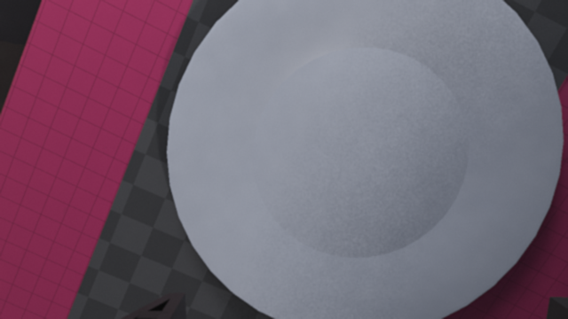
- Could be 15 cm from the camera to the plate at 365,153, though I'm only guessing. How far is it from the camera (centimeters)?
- 28.9 cm
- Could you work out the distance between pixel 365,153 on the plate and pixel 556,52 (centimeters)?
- 13.6 cm
